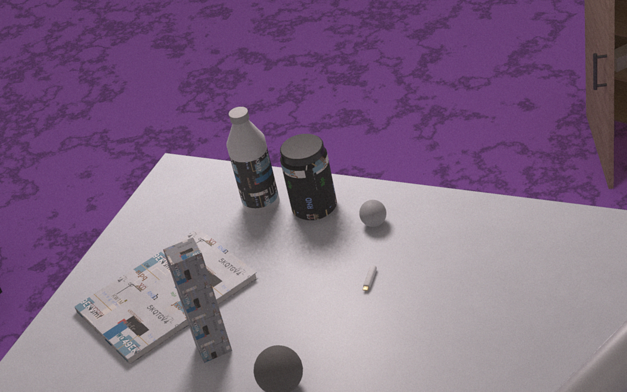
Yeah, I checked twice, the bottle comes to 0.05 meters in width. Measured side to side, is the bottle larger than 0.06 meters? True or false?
false
